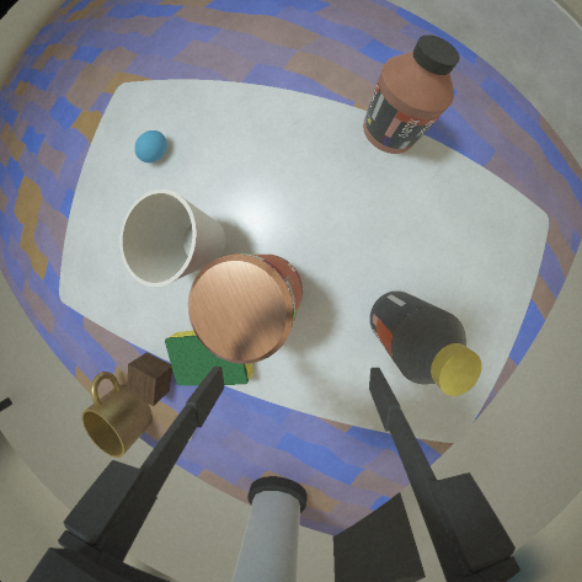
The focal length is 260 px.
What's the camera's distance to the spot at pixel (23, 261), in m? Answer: 0.32
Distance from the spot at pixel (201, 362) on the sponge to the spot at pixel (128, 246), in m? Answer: 0.14
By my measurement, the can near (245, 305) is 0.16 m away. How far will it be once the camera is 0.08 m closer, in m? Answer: 0.08
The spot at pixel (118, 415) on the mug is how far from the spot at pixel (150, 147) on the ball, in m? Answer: 0.32
